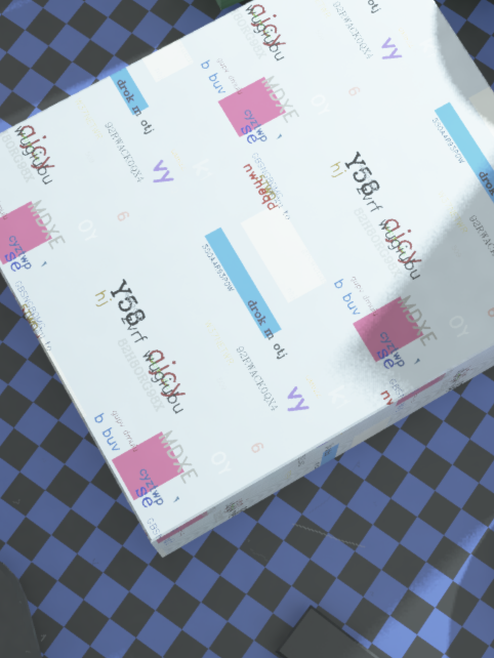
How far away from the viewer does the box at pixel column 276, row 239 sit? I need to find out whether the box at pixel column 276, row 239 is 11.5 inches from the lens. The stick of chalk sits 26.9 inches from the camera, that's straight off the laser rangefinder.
21.5 inches
